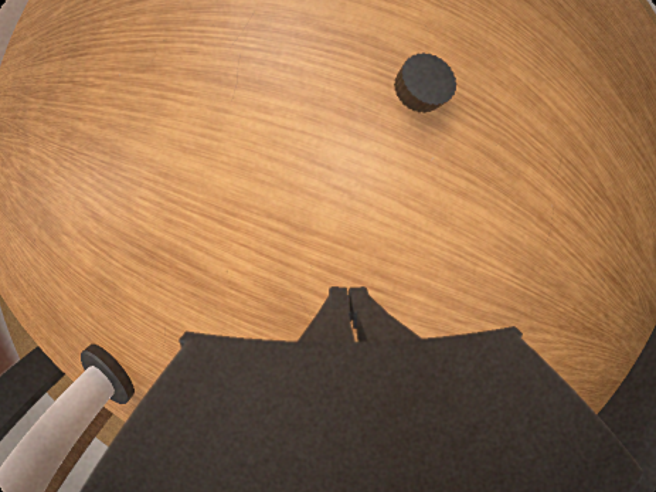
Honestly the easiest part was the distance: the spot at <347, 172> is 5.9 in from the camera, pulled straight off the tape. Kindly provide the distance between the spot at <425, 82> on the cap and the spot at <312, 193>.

around 3.8 in

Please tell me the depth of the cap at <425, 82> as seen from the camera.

around 4.5 in

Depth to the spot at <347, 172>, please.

5.9 in

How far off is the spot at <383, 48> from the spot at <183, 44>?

around 5.7 in

